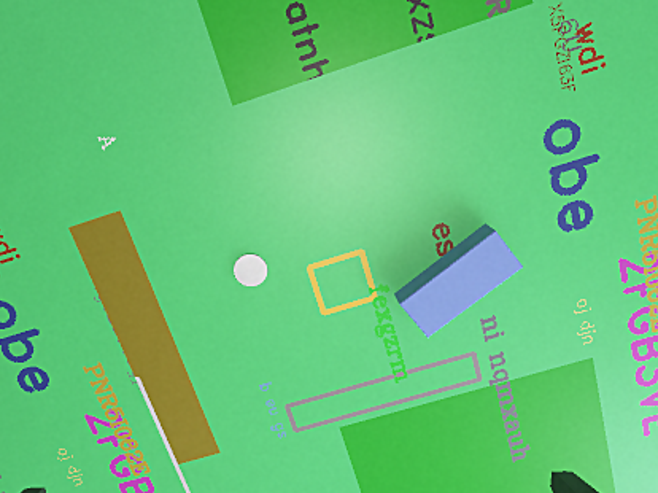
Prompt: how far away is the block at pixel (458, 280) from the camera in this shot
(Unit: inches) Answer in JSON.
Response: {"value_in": 15.4}

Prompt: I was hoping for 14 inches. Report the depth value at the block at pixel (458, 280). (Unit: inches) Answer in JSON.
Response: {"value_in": 15.4}

